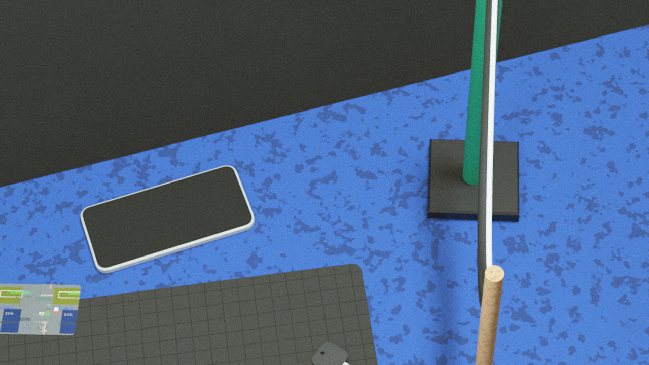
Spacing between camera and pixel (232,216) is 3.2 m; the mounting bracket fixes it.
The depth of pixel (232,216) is 3.2 m.
